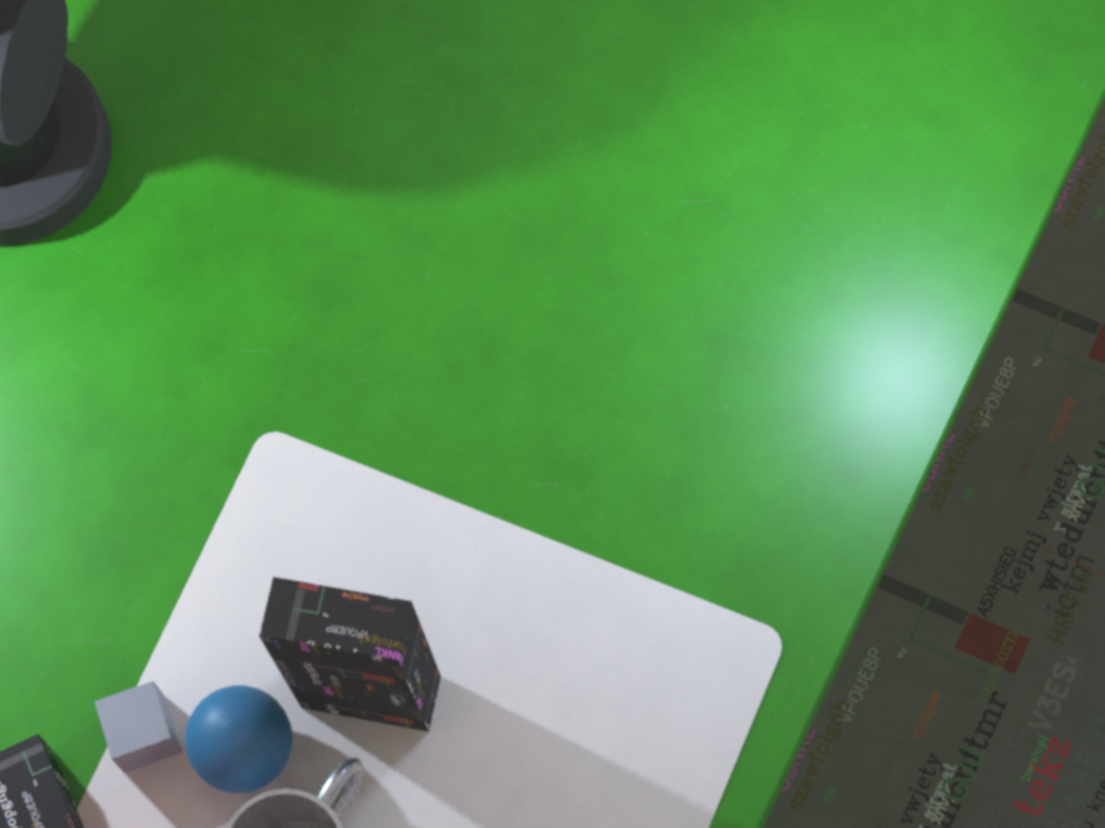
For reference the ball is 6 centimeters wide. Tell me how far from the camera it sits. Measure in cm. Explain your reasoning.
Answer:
Actual size ~ 6.0 cm (given)
Edge pixels: (186, 739), (291, 739)
Size in the image = 291 - 186 = 105 px
Focal length ~ 2920 px
Depth = focal length * actual size / size in the image = 2920 * 6.0 / 105 = 166.9 cm
